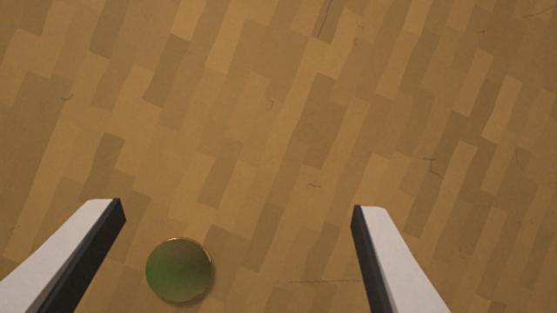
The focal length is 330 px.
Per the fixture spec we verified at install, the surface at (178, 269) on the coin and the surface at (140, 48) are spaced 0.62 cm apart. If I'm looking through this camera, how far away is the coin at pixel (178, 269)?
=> 13 cm
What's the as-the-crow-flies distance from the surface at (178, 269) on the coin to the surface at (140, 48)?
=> About 8.8 cm, going by the photo. Is 0.62 cm a typo?
